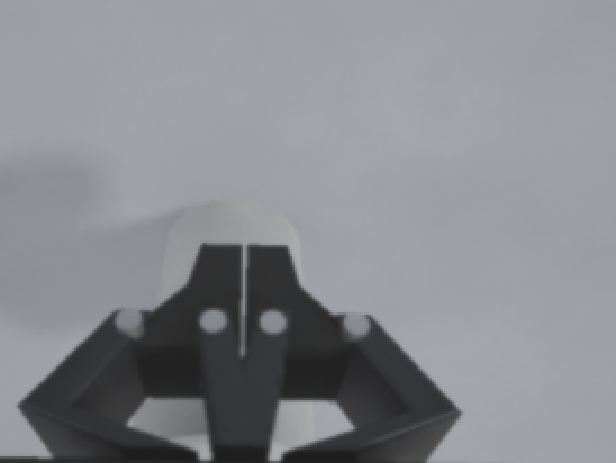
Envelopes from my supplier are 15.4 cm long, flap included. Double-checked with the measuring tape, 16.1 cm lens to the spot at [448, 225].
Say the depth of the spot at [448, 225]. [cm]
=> 16.1 cm
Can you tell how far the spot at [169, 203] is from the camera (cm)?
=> 14.6 cm
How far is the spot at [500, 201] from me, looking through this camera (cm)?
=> 15.5 cm
